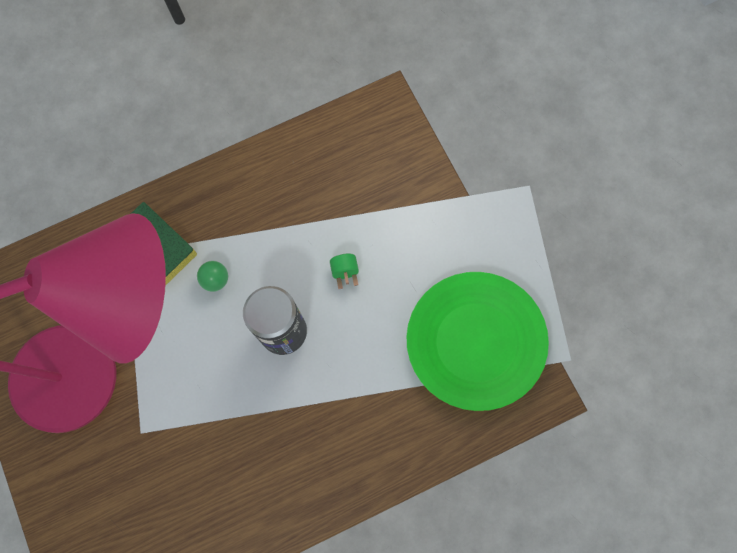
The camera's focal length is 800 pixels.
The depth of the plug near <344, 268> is 107.4 cm.
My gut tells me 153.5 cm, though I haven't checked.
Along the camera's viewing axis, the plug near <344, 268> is 107.4 cm out.
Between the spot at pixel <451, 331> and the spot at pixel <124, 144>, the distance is 112.7 cm.
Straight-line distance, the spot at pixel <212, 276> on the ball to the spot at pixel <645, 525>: 104.9 cm.
